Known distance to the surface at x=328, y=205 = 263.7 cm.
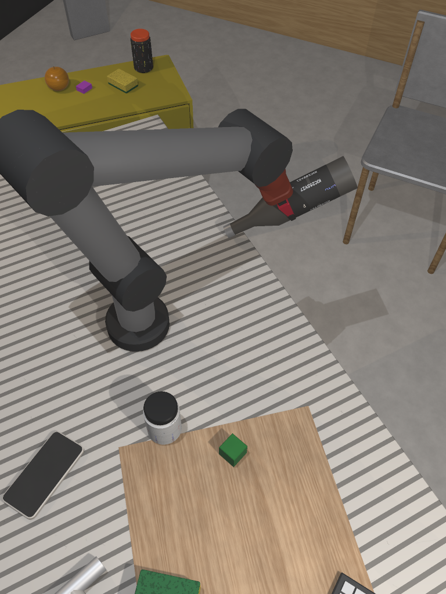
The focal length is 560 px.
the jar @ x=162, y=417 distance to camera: 93.1 cm
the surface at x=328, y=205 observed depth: 263.7 cm
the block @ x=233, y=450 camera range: 96.4 cm
